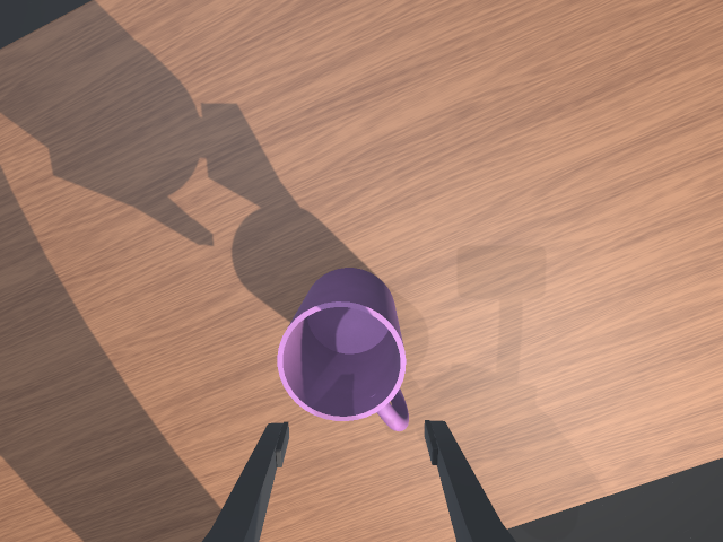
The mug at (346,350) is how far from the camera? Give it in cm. 30.9 centimetres.
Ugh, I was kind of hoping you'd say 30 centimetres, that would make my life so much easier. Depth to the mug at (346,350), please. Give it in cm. 30.9 centimetres.
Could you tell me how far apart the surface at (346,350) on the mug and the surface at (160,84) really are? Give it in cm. 23.3 centimetres.
